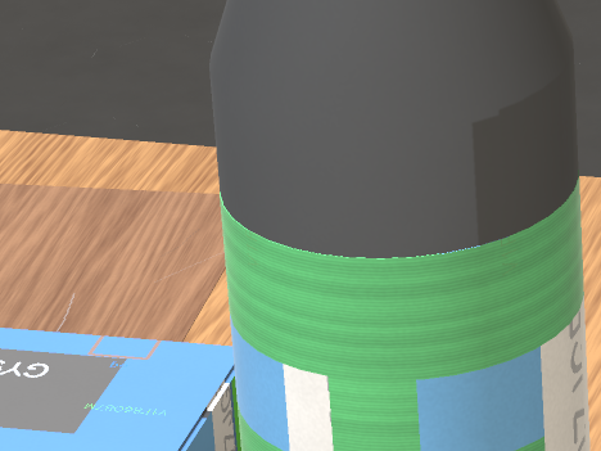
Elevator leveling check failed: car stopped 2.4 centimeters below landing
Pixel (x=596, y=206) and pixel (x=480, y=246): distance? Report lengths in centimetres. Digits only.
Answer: 27.7
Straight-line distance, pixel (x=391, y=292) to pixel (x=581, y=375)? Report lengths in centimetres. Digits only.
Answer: 4.7
